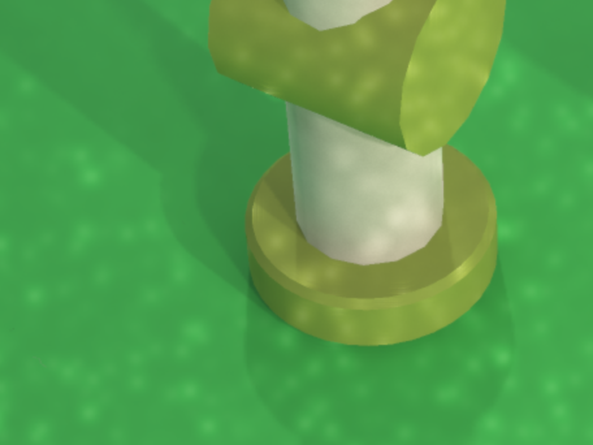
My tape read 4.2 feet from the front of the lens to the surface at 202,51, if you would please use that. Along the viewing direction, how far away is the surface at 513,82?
4.1 feet

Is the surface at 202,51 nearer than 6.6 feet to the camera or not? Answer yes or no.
yes

